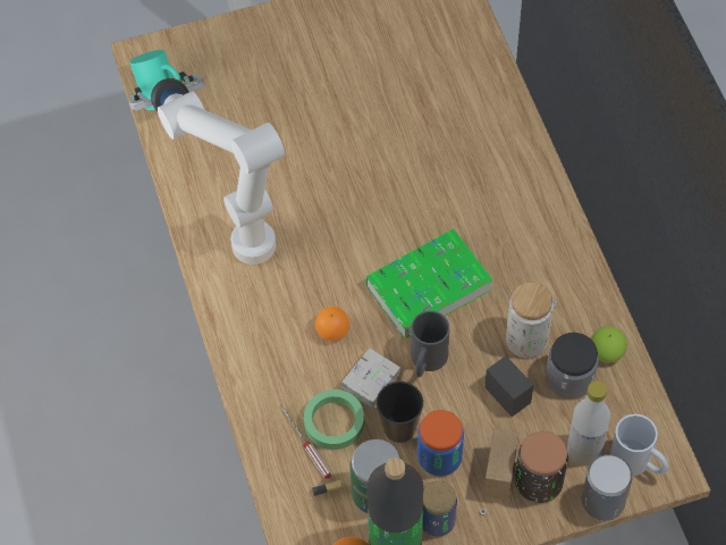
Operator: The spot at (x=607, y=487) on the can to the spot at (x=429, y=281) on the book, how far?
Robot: about 0.52 m
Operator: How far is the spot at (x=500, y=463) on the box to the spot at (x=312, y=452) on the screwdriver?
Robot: about 0.33 m
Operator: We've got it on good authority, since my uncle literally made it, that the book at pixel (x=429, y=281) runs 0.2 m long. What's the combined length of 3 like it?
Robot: 0.6 m
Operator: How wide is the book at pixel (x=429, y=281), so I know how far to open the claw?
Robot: about 0.14 m
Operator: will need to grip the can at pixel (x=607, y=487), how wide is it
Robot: about 0.07 m
